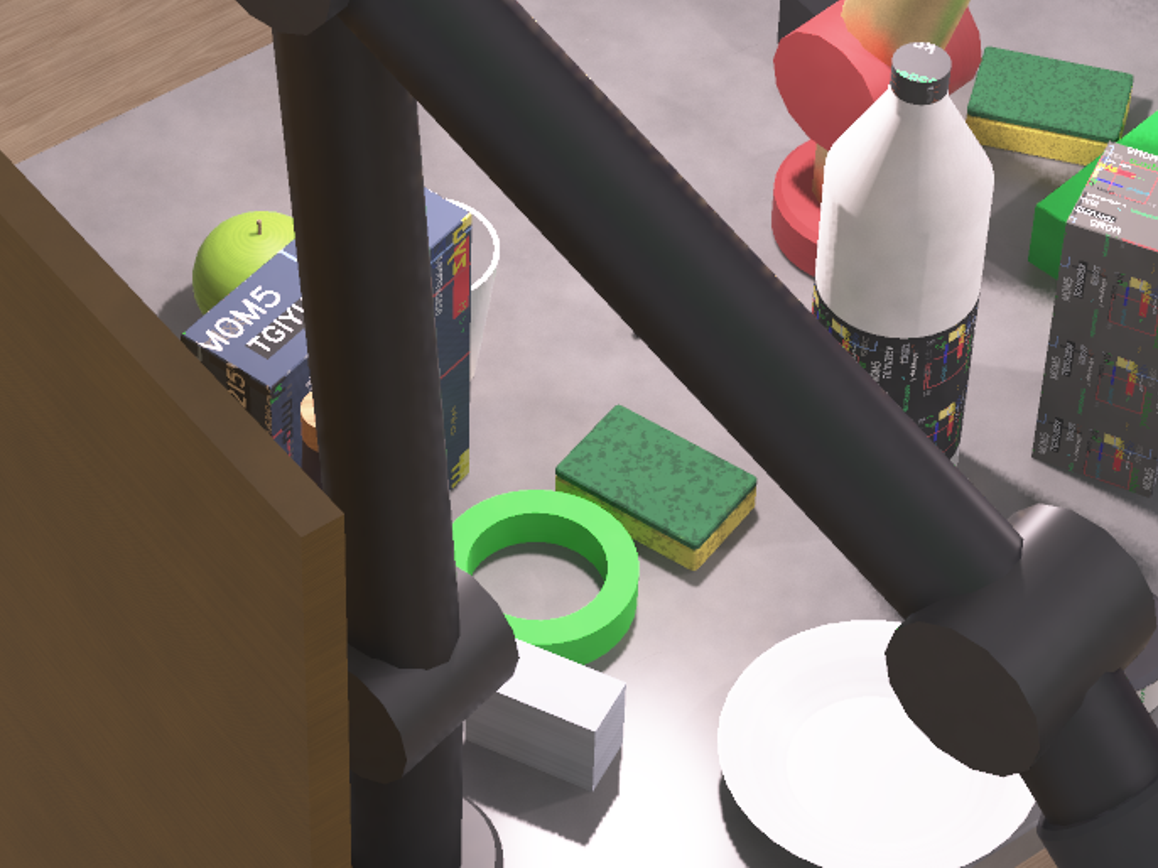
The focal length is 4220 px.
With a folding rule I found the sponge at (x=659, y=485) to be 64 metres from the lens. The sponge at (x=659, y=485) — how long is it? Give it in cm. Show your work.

64 metres can't be right, so I'll go by the picture.
Distance ≈ 231.5 cm
Edges: (578, 444), (733, 529)
Size in the image = √((733 − 578)² + (529 − 444)²) = 177 px
True size = distance × size in the image / focal length = 231.5 × 177 / 4220 = 9.7 cm
